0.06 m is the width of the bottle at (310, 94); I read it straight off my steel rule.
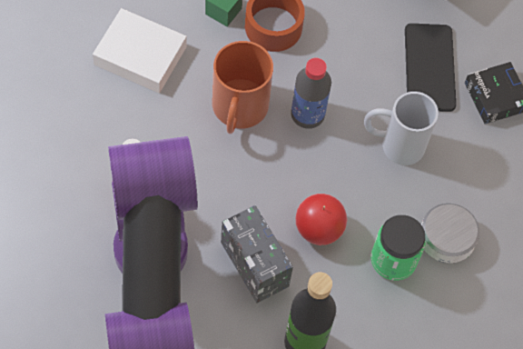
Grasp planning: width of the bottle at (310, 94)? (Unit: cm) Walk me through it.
Actual size ≈ 6.0 cm (your figure)
So the width is 6.0 cm.
